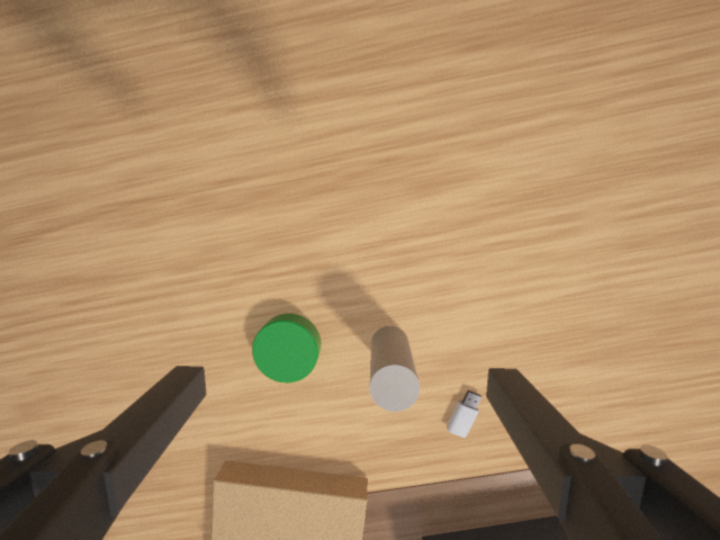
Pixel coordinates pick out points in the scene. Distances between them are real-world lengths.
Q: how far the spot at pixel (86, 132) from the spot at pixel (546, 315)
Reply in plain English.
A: The distance is about 39.6 cm.
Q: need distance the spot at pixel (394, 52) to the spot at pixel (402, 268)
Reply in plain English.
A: They're about 16.2 cm apart.
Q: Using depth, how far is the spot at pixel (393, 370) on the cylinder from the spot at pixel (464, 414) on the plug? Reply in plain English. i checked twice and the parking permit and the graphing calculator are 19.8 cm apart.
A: roughly 11.5 cm
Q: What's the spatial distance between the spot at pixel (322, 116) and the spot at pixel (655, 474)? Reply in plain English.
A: It's about 27.6 cm.
